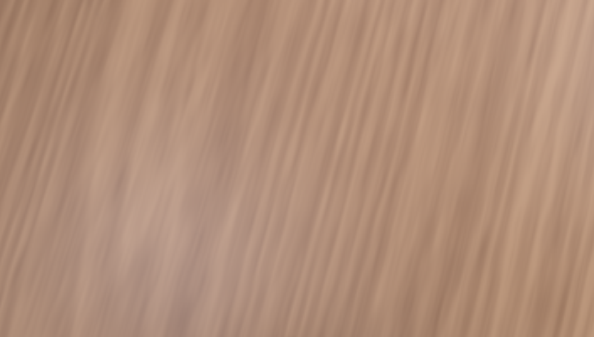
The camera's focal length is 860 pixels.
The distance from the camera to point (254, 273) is 19.1 cm.
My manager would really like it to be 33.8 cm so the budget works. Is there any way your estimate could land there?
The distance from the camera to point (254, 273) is 19.1 cm.
